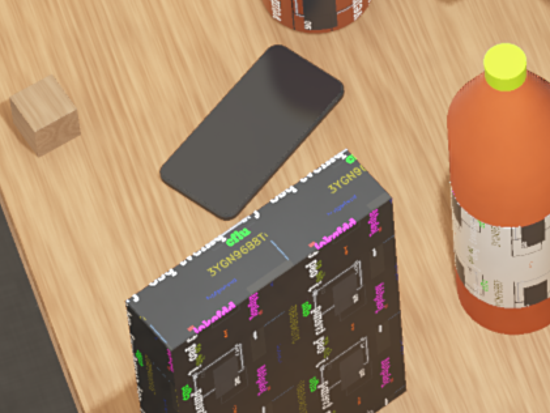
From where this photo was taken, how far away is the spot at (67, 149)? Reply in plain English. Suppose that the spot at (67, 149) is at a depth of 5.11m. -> The camera is 5.11m from the spot at (67, 149).
